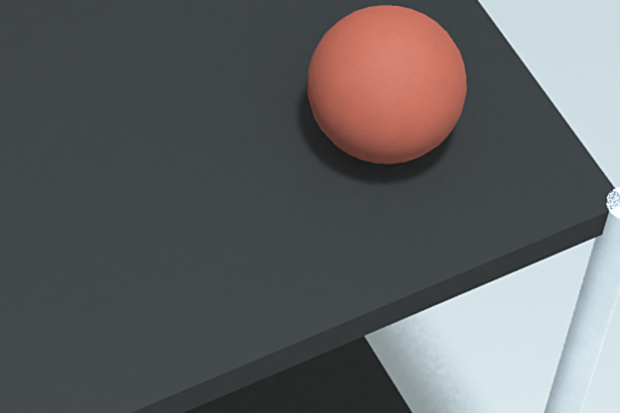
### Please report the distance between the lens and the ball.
Approximately 585 millimetres.

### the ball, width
Approximately 39 millimetres.

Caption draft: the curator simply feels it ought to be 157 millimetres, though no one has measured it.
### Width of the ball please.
Approximately 39 millimetres.

